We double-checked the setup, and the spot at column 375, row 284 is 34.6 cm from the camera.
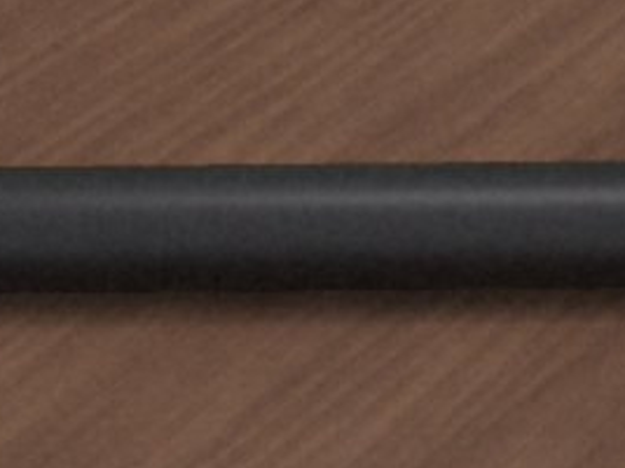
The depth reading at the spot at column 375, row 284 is 34.6 cm.
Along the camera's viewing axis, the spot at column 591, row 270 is 34.2 cm out.
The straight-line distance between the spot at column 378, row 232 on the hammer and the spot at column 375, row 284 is 0.9 cm.
